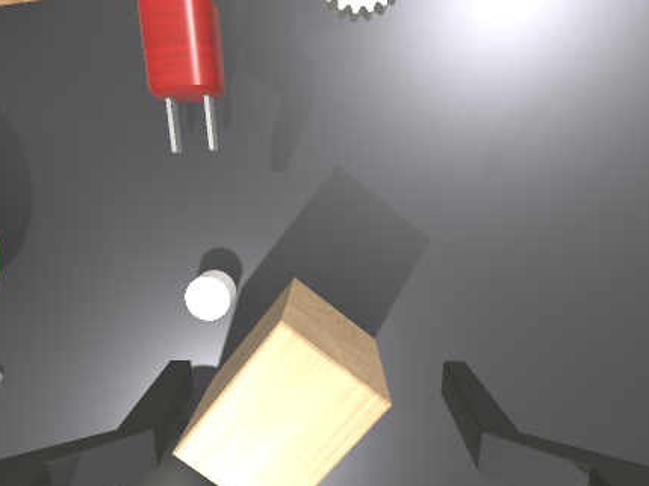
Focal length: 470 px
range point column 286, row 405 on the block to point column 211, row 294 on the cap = 57 mm
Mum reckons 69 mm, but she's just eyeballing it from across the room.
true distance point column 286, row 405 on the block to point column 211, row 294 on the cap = 57 mm
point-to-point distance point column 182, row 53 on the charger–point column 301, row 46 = 43 mm
